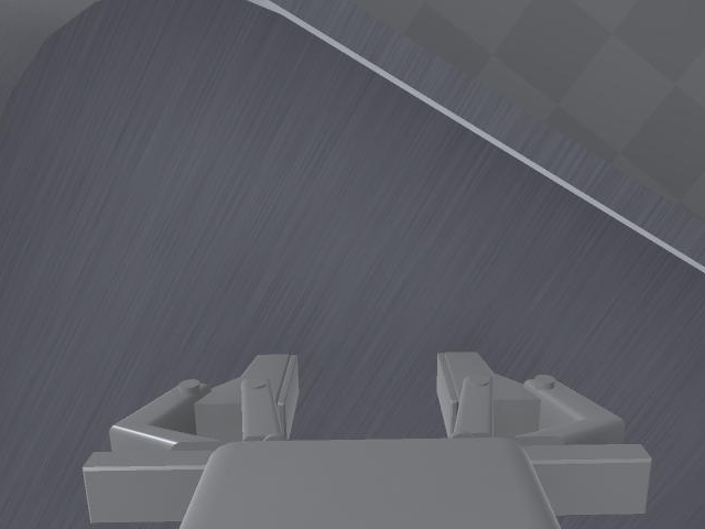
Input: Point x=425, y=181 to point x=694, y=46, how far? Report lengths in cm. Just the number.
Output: 7.4
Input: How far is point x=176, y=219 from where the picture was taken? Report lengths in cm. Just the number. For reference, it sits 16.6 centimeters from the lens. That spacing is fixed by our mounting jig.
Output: 16.6
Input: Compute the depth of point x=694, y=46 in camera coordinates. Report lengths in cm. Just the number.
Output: 15.4
